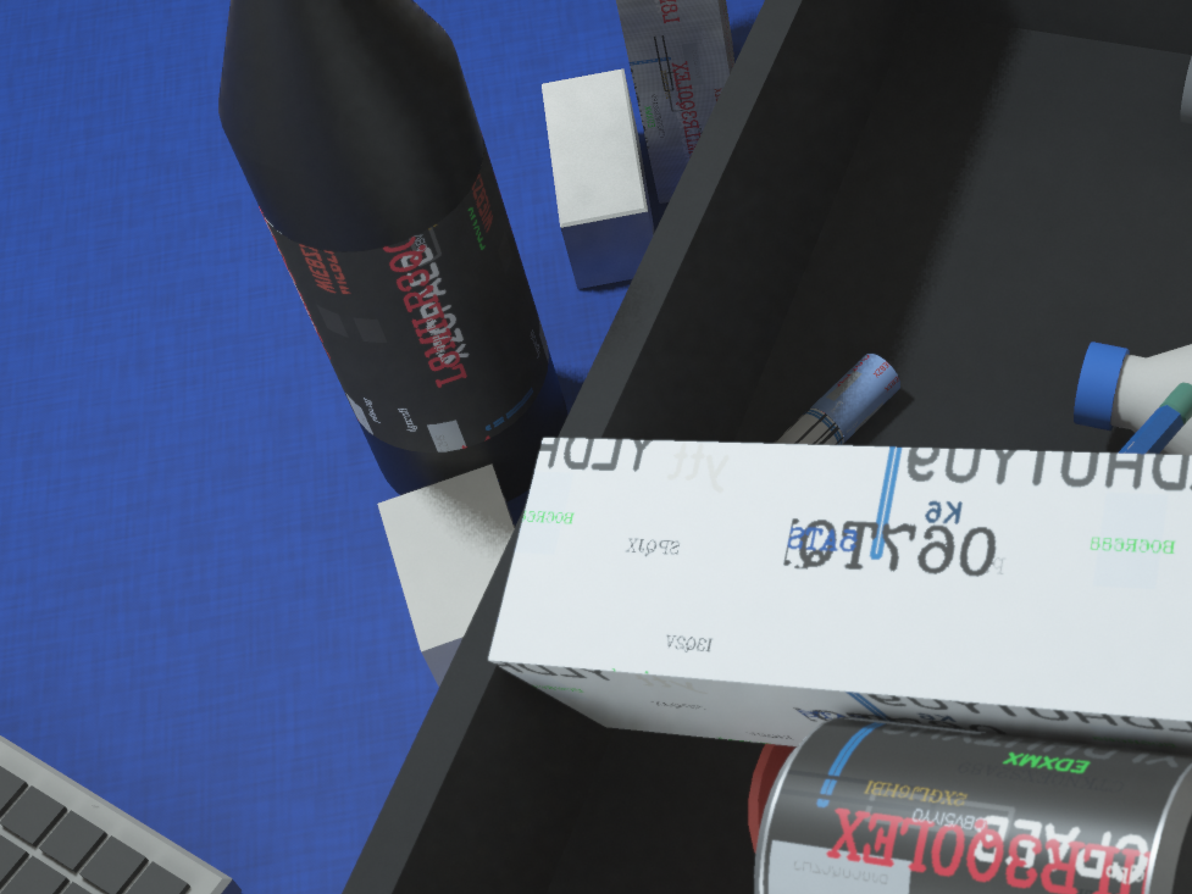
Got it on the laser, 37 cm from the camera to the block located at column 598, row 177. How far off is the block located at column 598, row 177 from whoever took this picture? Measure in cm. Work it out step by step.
Distance from the camera: about 37.0 cm (given)
So the depth is 37.0 cm.
